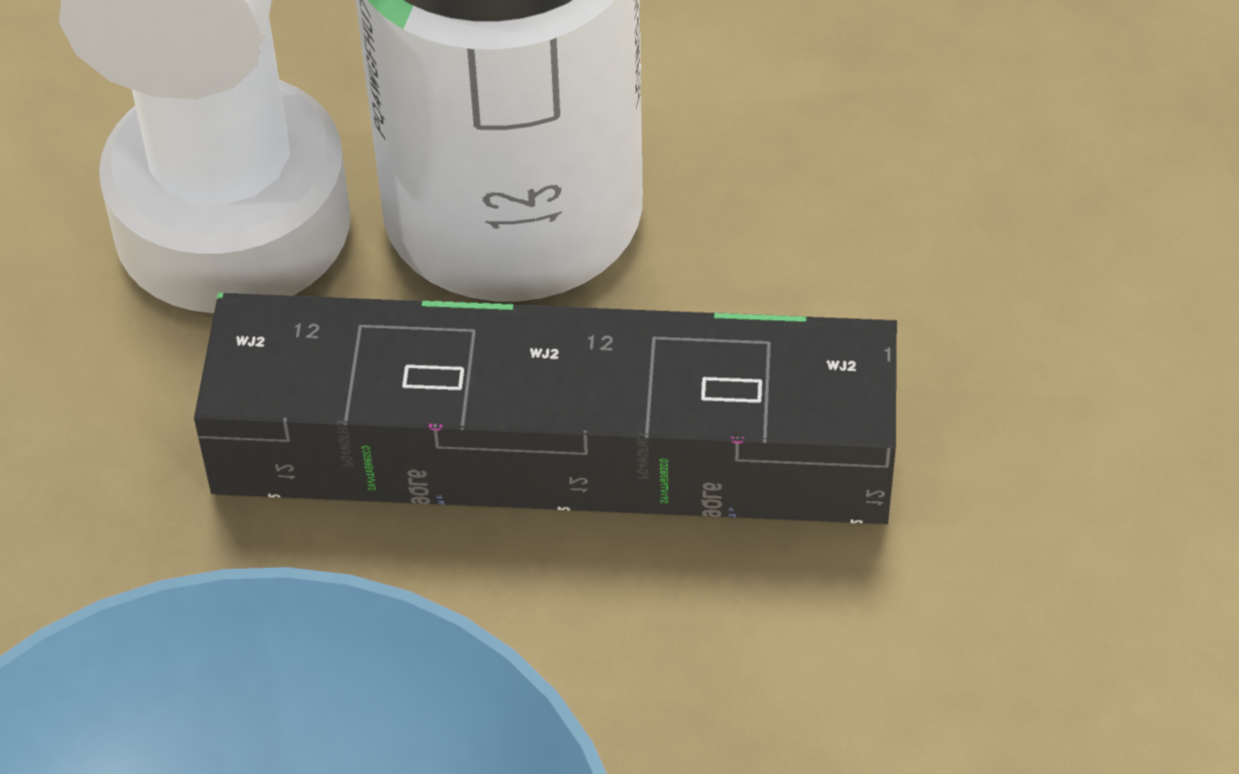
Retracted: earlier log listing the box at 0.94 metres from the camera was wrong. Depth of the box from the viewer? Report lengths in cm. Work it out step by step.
Physical size: about 5.6 cm
Opposite edges: (541, 508), (550, 306)
Apparent size = sqrt((550 - 541)^2 + (508 - 306)^2) = 202 px
Focal length: about 2860 px
Depth = focal length * physical size / apparent size = 2860 * 5.6 / 202 = 79.3 cm
